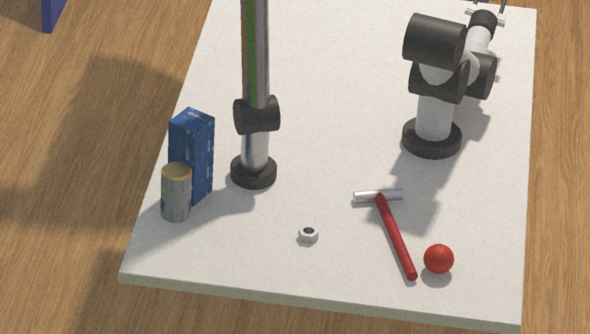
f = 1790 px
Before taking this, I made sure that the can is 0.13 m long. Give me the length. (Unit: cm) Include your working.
True span: about 13.0 cm, as given
No estimate is needed, so the answer is 13.0 cm.
